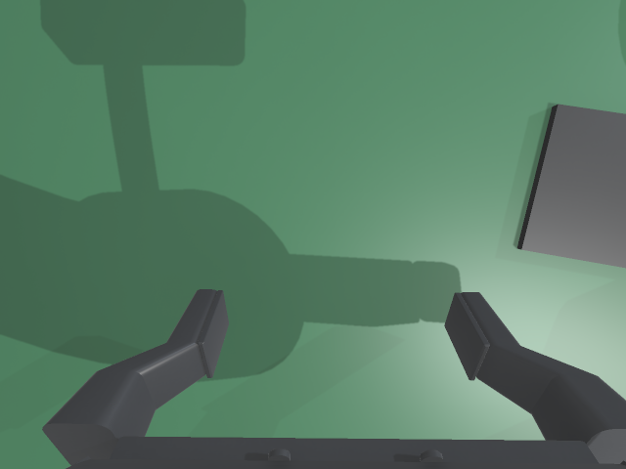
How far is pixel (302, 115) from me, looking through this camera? Approximately 13.4 cm
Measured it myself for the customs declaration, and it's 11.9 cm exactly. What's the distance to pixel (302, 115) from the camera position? 11.9 cm
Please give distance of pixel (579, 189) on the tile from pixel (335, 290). Approximately 9.4 cm
